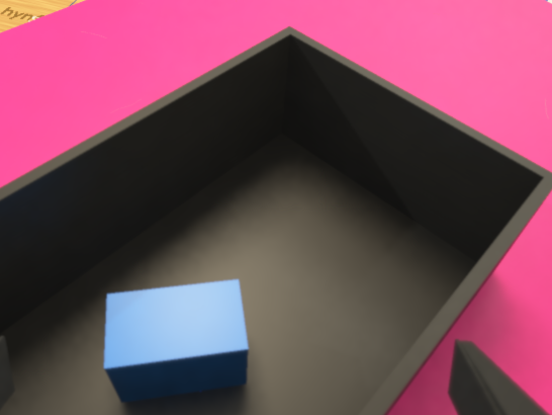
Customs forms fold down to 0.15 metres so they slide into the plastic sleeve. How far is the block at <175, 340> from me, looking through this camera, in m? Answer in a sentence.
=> The camera sees the block at <175, 340> at a depth of 0.136 meters.
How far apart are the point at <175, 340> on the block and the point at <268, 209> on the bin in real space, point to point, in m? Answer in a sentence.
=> Going straight from the point at <175, 340> on the block to the point at <268, 209> on the bin covers 0.075 meters.
